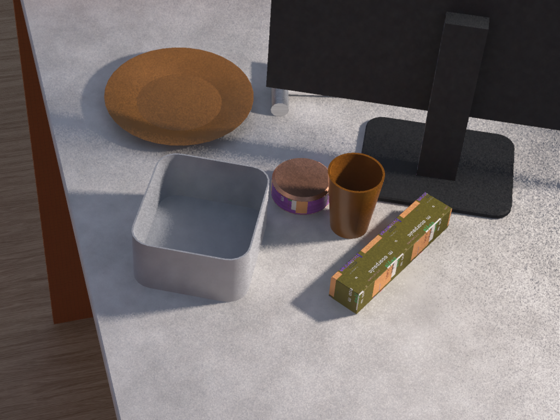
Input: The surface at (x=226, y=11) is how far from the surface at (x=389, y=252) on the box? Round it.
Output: Approx. 0.6 metres
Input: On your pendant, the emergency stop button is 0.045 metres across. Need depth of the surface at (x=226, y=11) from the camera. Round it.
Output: Approx. 2 metres
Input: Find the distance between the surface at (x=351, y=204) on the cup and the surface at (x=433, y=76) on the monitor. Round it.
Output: Approx. 0.2 metres
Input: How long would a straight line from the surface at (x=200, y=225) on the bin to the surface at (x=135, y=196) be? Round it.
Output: Approx. 0.1 metres
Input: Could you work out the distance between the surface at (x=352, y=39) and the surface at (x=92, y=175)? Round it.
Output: Approx. 0.4 metres
